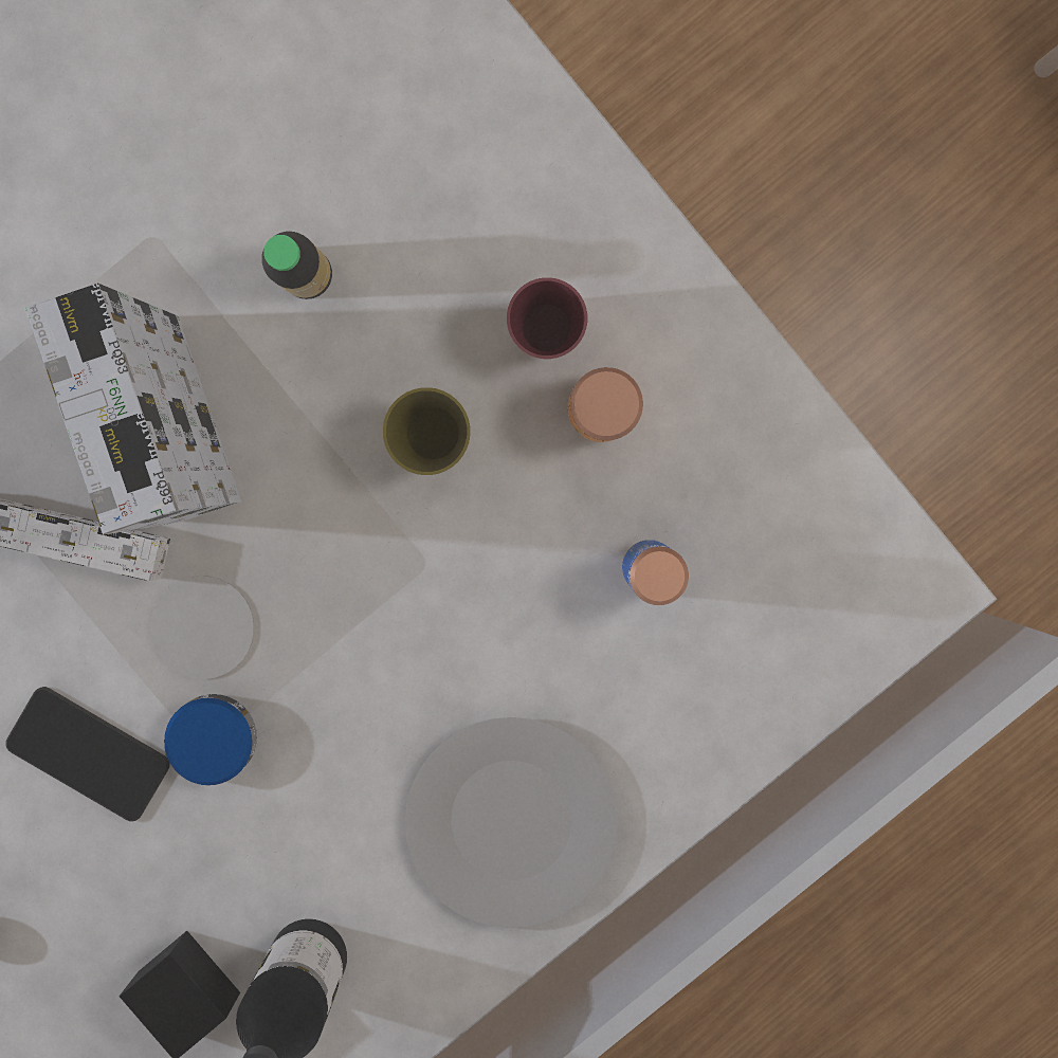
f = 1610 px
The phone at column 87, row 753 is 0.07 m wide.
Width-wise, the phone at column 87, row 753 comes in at 0.07 m.
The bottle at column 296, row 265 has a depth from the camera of 1.37 m.
